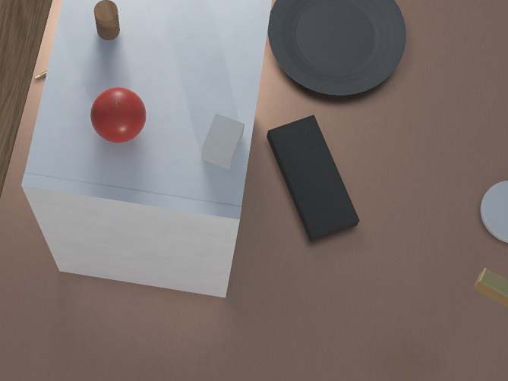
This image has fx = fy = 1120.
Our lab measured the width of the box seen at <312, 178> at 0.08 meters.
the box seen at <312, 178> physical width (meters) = 0.08
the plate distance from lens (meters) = 1.78
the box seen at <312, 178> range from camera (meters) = 1.66
